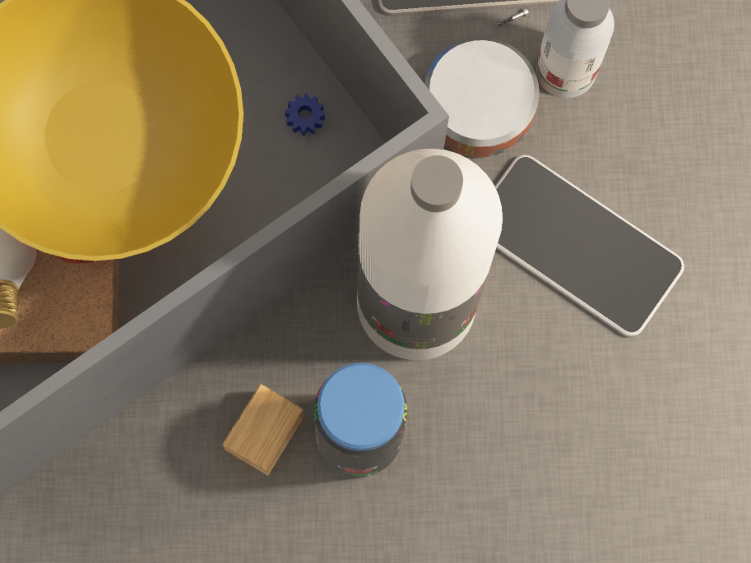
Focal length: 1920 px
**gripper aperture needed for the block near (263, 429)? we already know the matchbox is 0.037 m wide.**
0.04 m.

